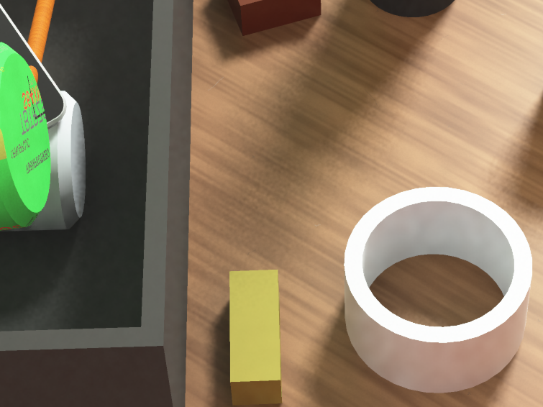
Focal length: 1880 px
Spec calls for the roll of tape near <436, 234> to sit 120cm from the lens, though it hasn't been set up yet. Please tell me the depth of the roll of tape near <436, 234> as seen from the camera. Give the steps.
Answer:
Real span ≈ 9.1 cm
Endpoints: (344, 290), (529, 290)
Span in pixels = 529 − 344 = 185 px
Depth = focal length × real span / span in pixels = 1880 × 9.1 / 185 = 92.5 cm
